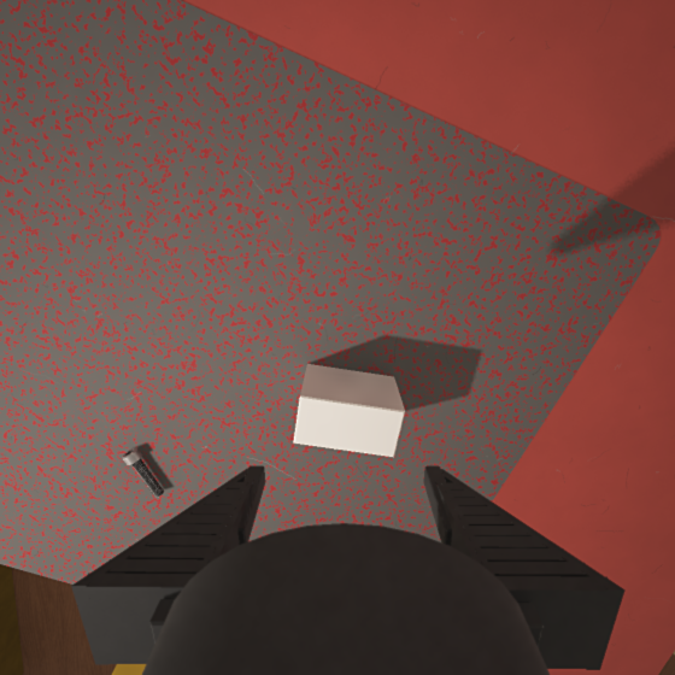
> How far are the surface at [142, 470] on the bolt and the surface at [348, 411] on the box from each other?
That's roughly 0.185 m.
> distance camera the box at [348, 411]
Depth: 0.231 m.
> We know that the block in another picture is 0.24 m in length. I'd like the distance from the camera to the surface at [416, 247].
It's about 0.251 m away.
